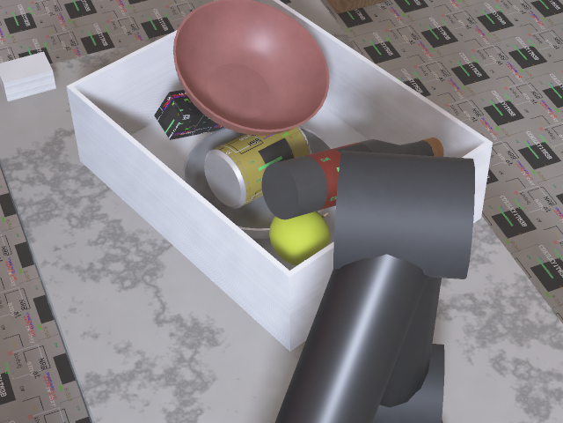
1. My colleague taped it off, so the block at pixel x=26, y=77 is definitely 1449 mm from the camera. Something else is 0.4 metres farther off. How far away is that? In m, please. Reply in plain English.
That comes to 1.849 metres.
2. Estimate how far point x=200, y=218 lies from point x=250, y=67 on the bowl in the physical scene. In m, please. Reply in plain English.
Straight line: 0.231 metres.
